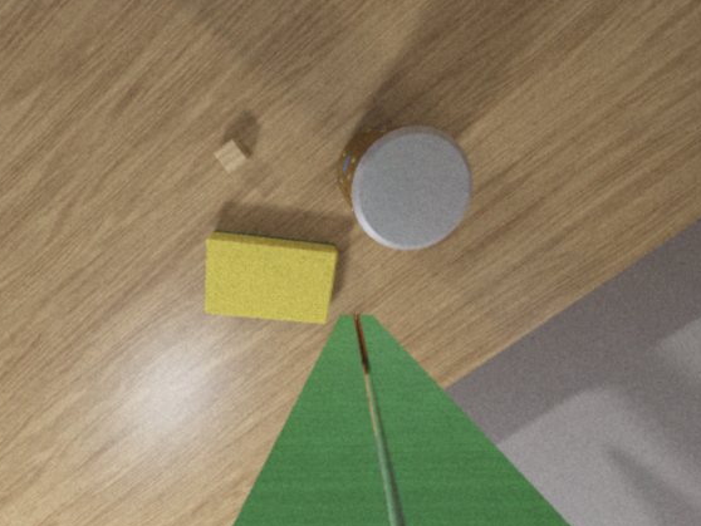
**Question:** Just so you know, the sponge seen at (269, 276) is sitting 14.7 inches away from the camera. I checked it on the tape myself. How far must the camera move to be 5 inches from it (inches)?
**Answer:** That comes to 9.7 inches.

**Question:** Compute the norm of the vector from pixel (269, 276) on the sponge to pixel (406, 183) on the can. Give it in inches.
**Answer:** Between pixel (269, 276) on the sponge and pixel (406, 183) on the can, the distance is 7.1 inches.

